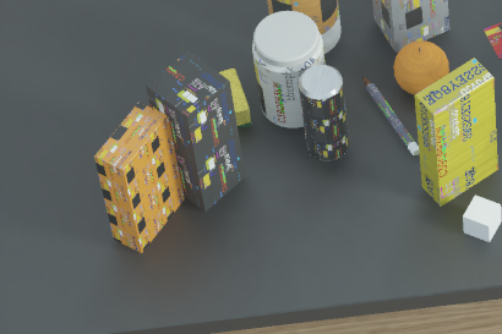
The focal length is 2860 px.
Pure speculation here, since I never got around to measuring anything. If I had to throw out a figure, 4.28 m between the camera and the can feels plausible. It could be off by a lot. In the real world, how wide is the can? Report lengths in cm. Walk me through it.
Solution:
Distance ≈ 345.8 cm
Edge pixels: (302, 115), (346, 110)
Size in pixels = sqrt((346 - 302)^2 + (115 - 110)^2) = 44 px
Physical size = distance * size in pixels / focal length = 345.8 * 44 / 2860 = 5.3 cm
